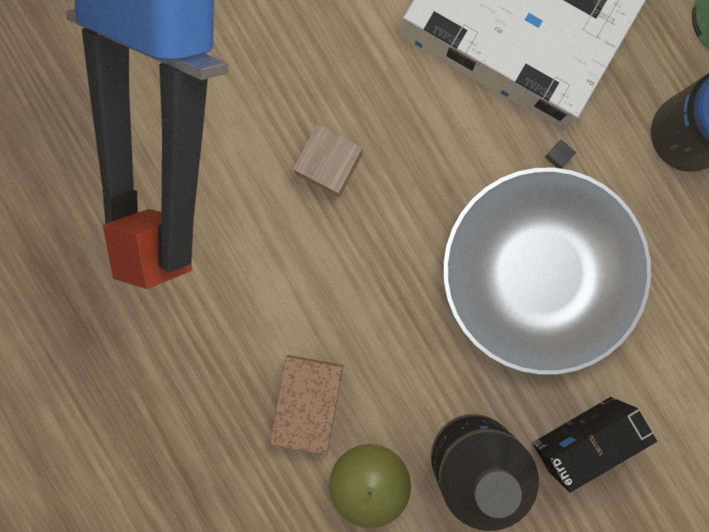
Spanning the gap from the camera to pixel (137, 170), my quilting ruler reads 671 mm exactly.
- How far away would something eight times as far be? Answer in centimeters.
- That comes to 536.8 cm.
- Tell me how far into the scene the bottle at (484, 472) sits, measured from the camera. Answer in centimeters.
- Depth: 54.3 cm.
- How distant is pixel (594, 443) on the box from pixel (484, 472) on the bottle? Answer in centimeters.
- 8.8 cm
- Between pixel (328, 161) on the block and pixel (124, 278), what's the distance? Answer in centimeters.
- Straight line: 18.9 cm.
